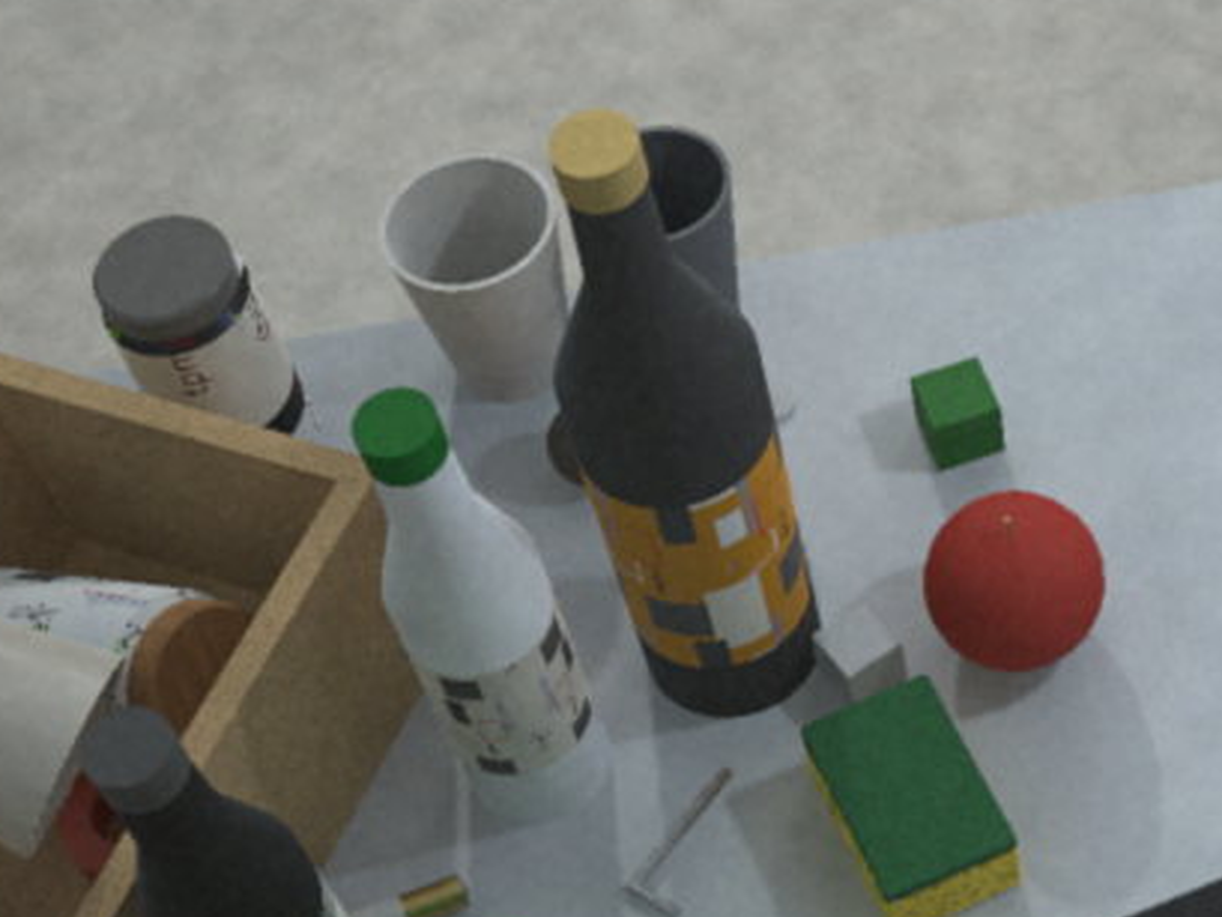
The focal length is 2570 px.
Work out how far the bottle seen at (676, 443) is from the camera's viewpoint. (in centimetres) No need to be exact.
about 91 centimeters
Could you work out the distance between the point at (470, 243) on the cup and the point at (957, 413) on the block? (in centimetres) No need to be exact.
about 24 centimeters
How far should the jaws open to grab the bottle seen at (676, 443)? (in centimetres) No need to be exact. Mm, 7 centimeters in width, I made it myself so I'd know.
7 centimeters
